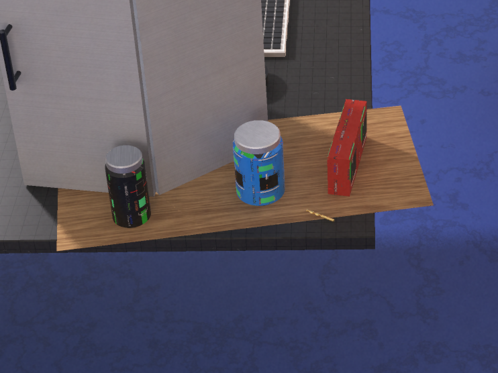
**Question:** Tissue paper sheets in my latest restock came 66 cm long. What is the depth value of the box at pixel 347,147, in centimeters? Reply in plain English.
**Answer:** I'd estimate 224 cm.

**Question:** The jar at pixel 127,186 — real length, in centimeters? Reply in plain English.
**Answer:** My estimate is 14 cm.

